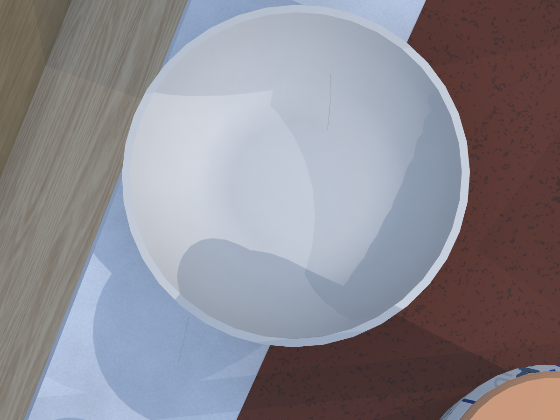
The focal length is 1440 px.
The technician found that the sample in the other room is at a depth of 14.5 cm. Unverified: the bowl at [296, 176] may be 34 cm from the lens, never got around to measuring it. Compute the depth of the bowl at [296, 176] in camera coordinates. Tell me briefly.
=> Along the camera's viewing axis, the bowl at [296, 176] is 56.9 cm out.
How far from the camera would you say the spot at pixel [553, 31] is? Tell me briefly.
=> The distance between the lens and the spot at pixel [553, 31] is 57.5 cm.
